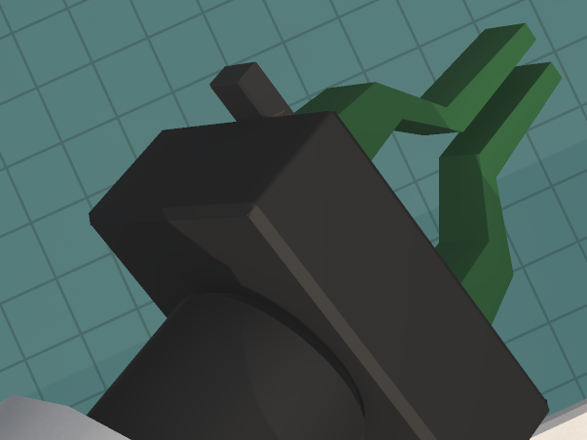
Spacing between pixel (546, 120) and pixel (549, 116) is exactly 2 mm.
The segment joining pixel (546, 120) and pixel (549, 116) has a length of 2 mm.
